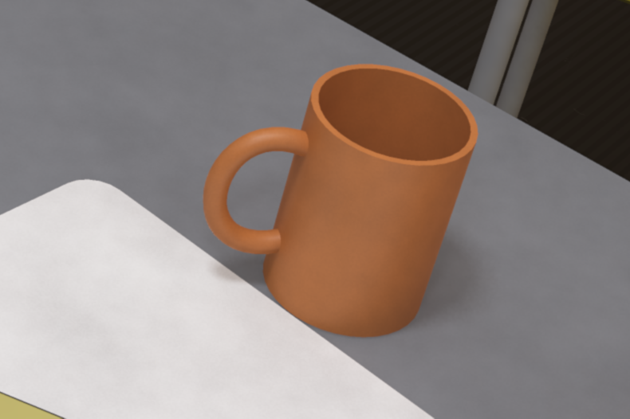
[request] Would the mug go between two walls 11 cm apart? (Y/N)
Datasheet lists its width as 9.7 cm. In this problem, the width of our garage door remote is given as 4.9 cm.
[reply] Y
